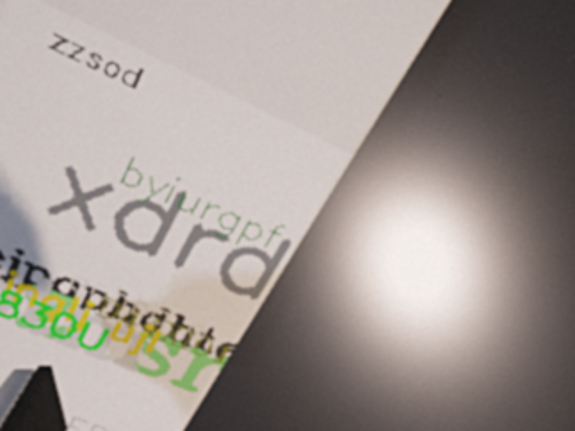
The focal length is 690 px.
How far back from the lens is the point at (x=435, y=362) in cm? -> approx. 22.4 cm
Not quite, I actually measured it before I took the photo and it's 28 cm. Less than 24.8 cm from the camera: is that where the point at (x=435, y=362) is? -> no
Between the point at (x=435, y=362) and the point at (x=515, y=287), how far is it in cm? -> approx. 4.5 cm
